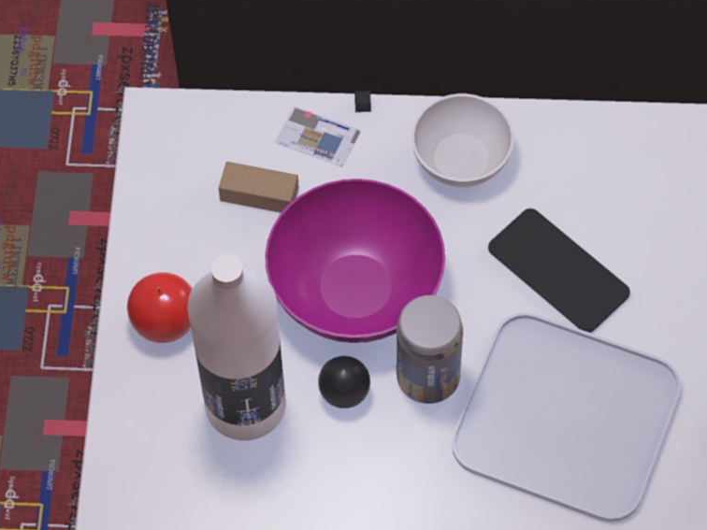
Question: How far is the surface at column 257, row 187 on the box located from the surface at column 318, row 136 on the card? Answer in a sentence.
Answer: Measured in 3D, the distance from the surface at column 257, row 187 on the box to the surface at column 318, row 136 on the card is 0.11 metres.

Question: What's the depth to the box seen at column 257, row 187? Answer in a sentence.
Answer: The box seen at column 257, row 187 sits 2.48 metres from the camera.

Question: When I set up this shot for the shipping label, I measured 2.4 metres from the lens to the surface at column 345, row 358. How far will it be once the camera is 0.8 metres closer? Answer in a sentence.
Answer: That would be 1.6 metres.

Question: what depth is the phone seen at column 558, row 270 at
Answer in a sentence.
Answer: The scene depth at the phone seen at column 558, row 270 is 2.5 metres.

